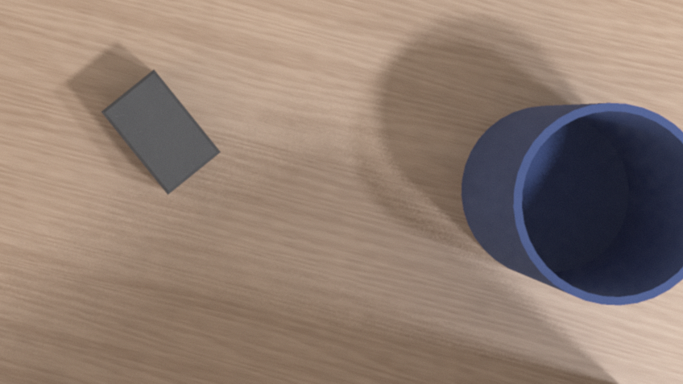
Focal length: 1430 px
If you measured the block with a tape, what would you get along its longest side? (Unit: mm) 42 mm
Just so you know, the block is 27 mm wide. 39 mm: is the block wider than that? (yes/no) no
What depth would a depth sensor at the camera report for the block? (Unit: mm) 579 mm
